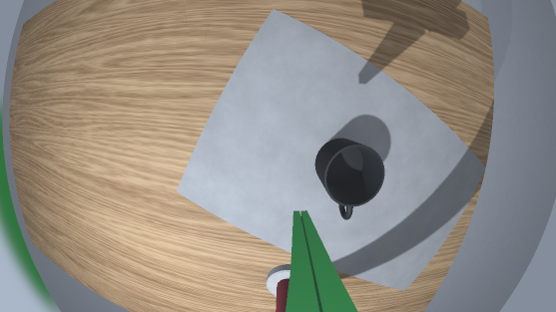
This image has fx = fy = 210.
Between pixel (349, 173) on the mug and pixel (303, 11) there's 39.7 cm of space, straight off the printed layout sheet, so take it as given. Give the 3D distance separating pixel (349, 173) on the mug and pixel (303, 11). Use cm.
39.7 cm
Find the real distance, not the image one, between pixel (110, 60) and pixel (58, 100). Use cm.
Around 33.2 cm
